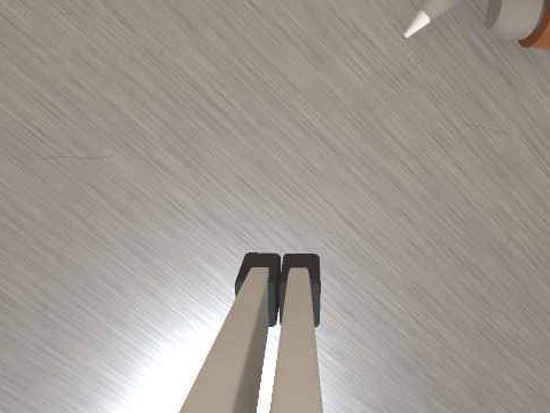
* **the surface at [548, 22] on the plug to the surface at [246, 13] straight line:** 9.8cm
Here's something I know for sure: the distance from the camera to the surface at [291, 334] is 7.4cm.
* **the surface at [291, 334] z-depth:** 7.4cm
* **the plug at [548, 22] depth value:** 11.3cm
